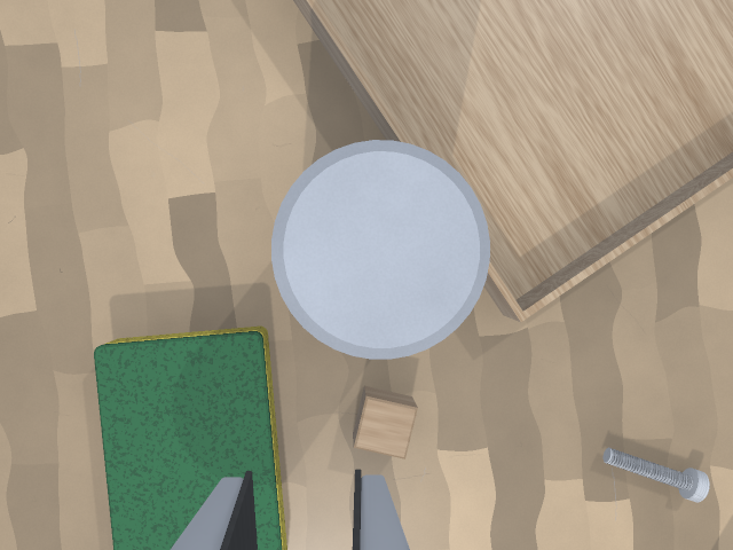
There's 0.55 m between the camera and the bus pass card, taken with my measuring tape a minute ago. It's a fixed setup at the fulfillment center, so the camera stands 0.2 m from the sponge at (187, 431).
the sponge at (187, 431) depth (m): 0.2
